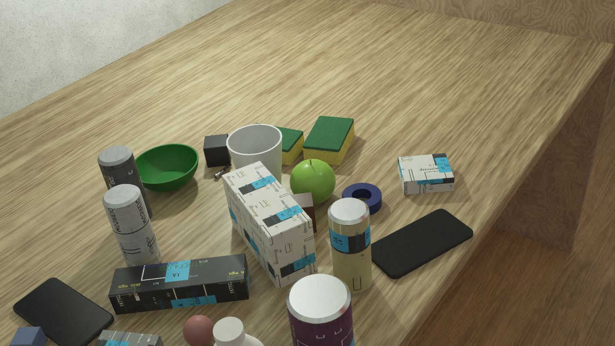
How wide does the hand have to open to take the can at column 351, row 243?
51 mm.

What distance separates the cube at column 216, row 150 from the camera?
1066 mm.

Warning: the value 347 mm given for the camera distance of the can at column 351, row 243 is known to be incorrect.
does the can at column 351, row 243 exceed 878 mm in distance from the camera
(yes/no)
No.

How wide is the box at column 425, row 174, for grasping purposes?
86 mm.

